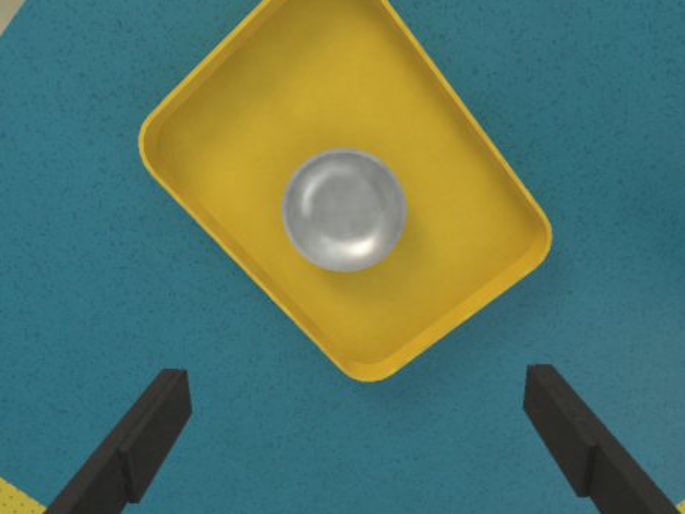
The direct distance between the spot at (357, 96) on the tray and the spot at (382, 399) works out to 0.25 metres.
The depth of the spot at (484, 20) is 0.29 metres.
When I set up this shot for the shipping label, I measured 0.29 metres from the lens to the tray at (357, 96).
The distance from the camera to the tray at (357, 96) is 0.29 metres.
